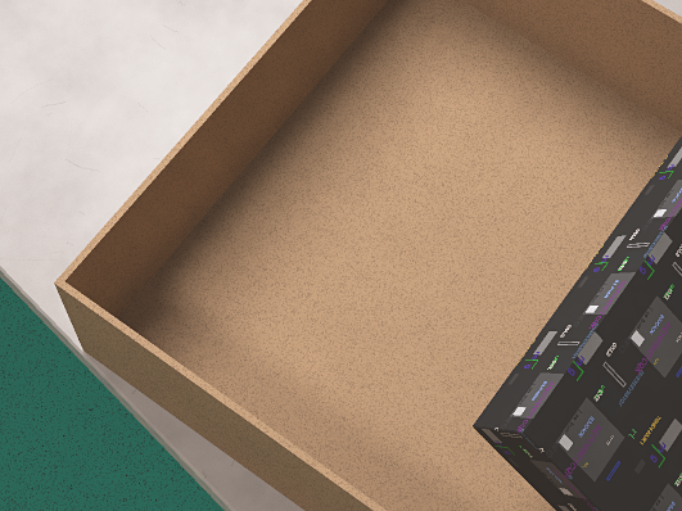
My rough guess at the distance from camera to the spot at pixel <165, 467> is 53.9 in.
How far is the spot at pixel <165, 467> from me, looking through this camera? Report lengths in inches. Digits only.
65.1
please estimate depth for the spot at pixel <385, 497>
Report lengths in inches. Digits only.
37.7
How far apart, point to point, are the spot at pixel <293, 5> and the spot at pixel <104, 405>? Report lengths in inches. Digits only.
28.2
